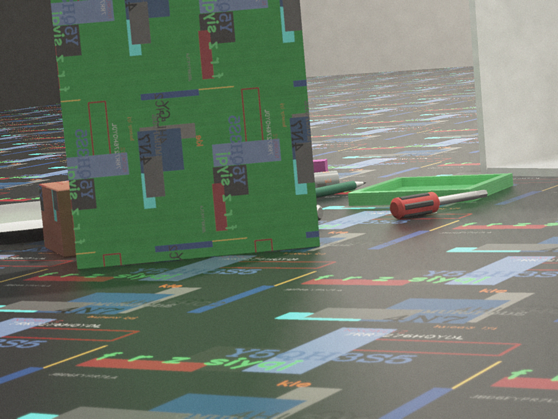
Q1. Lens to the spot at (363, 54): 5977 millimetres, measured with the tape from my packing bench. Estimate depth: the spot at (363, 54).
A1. The camera is 5977 millimetres from the spot at (363, 54).

